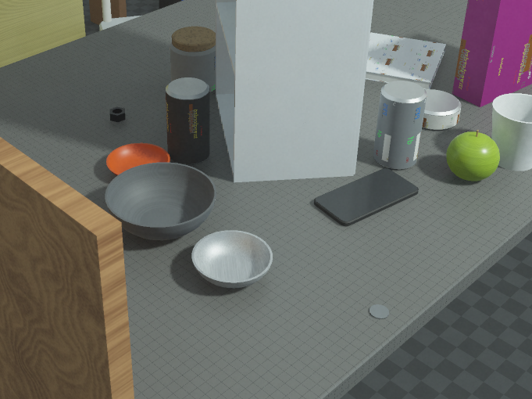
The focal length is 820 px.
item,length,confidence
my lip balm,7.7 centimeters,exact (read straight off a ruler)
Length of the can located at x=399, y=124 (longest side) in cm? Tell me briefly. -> My estimate is 13.4 centimeters.
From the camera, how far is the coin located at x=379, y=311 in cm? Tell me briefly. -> About 98.5 centimeters.
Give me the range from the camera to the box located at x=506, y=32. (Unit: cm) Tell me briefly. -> Its depth is about 135.1 centimeters.
